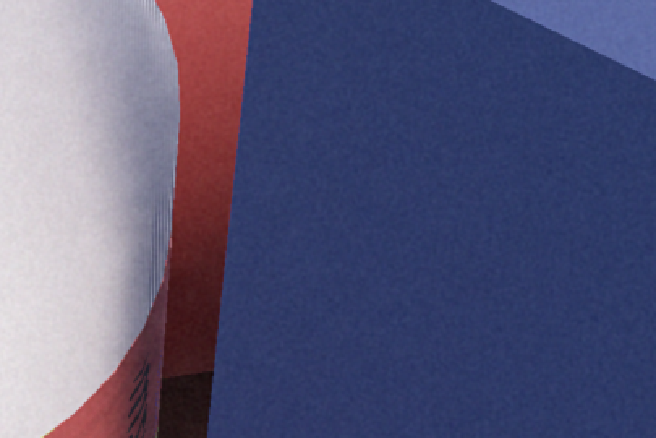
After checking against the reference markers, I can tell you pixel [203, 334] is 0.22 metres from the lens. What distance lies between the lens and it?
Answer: 0.22 metres.
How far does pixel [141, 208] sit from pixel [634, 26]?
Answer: About 0.057 metres.
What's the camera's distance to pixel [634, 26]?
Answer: About 0.099 metres.
